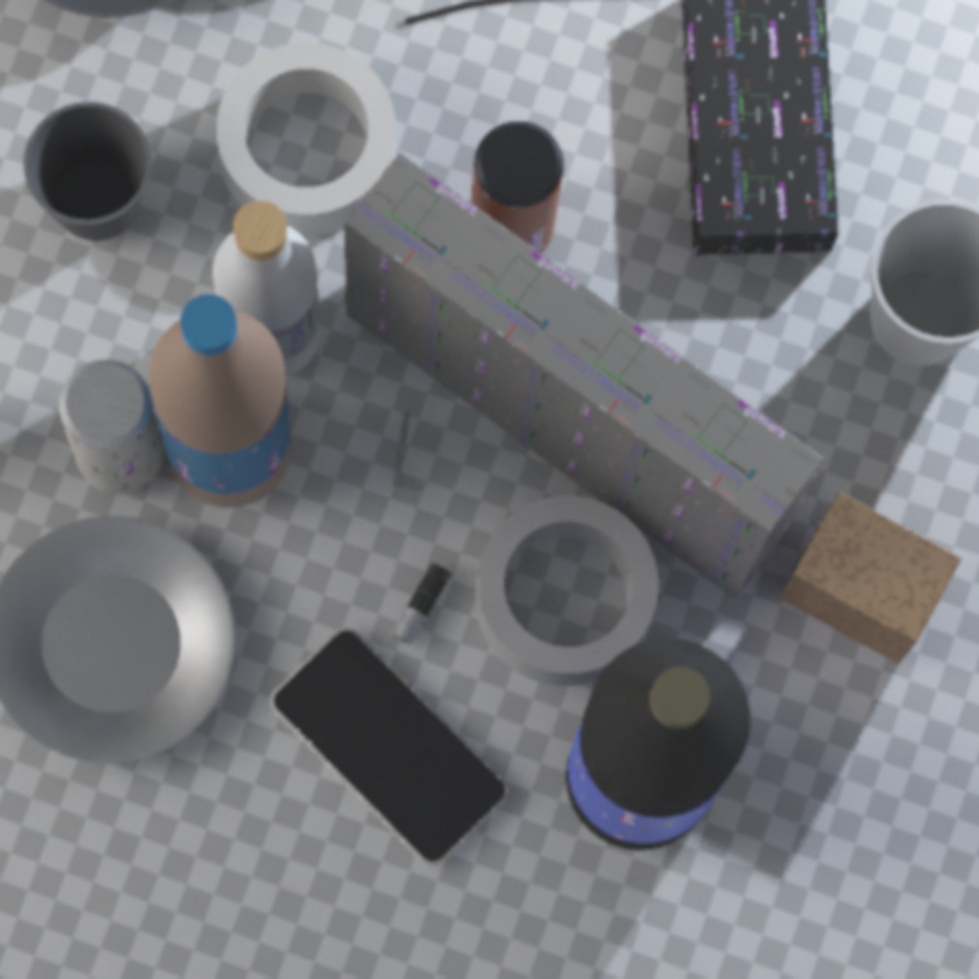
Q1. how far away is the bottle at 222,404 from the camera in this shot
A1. around 207 centimetres

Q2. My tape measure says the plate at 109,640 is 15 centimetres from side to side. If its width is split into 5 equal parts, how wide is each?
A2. 3 centimetres

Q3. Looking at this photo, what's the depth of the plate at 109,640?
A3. around 227 centimetres

